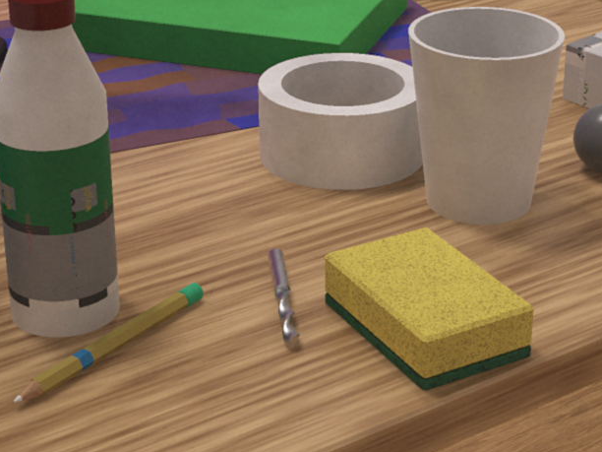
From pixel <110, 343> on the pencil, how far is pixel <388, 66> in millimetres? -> 303 millimetres
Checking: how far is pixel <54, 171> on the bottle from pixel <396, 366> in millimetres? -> 186 millimetres
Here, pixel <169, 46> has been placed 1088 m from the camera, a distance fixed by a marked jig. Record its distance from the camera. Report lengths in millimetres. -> I think there's been a mix-up: it looks like 1088 millimetres, not 1088 m.
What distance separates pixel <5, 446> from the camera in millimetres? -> 681 millimetres
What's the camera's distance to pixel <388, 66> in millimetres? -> 957 millimetres
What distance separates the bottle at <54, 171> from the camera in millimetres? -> 722 millimetres
